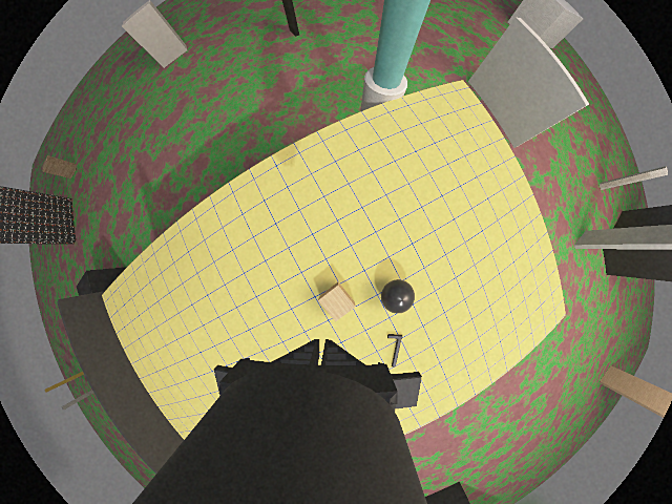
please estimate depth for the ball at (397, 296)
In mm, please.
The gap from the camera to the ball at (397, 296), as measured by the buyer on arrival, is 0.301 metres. 301 mm
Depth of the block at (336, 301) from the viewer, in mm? 319 mm
